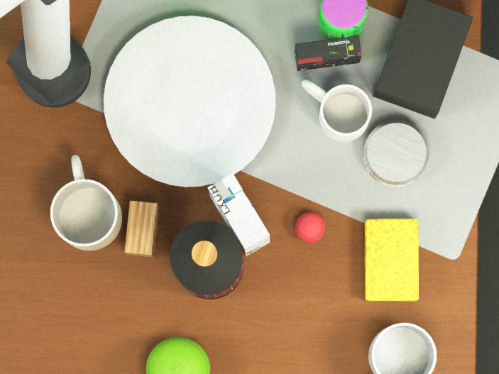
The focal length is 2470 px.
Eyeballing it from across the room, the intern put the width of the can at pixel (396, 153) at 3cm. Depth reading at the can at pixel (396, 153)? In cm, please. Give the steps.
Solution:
Actual span ~ 8.5 cm
Endpoints: (363, 153), (429, 153)
Apparent span = 429 - 363 = 66 px
Depth = focal length * actual span / apparent span = 2470 * 8.5 / 66 = 318.1 cm
